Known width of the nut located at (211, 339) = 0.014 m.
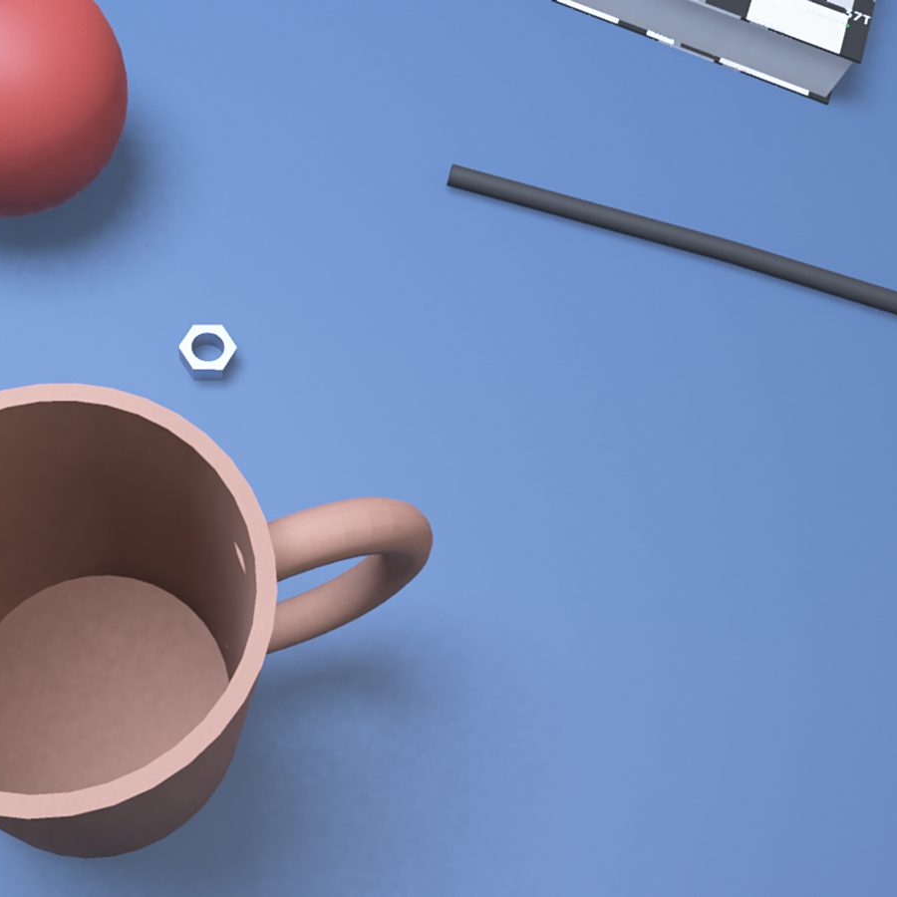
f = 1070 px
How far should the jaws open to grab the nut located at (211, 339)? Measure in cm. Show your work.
Physical size ≈ 1.4 cm (as stated)
So the width is 1.4 cm.
